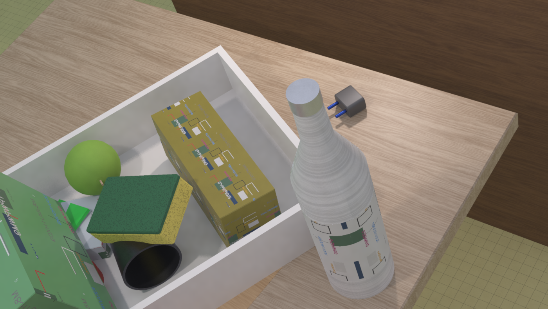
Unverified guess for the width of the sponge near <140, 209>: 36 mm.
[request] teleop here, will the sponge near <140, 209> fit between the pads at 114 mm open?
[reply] yes
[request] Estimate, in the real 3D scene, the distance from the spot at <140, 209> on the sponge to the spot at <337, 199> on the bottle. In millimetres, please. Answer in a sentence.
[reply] Taking depth into account, the spot at <140, 209> on the sponge and the spot at <337, 199> on the bottle are 264 mm apart.
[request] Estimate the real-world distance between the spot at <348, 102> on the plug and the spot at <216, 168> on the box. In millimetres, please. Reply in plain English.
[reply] Straight-line distance, the spot at <348, 102> on the plug to the spot at <216, 168> on the box: 208 mm.
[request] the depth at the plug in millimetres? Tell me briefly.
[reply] The camera depth at the plug is 1102 mm.
